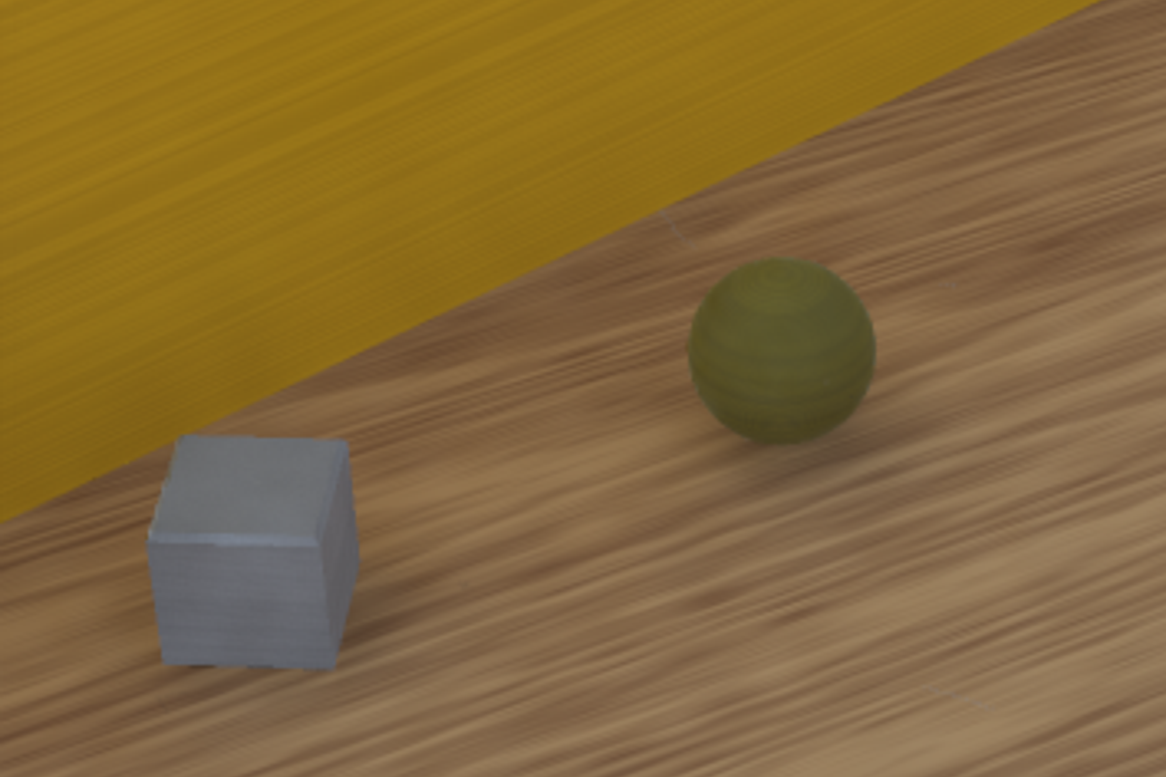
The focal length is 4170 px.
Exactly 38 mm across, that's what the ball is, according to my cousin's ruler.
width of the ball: 38 mm.
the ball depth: 852 mm.
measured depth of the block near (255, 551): 799 mm.
